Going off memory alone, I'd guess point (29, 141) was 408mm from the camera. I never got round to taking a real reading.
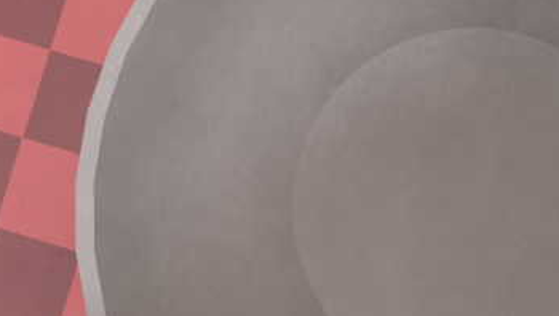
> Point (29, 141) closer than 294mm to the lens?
Yes
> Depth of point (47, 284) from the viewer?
It's about 214mm away.
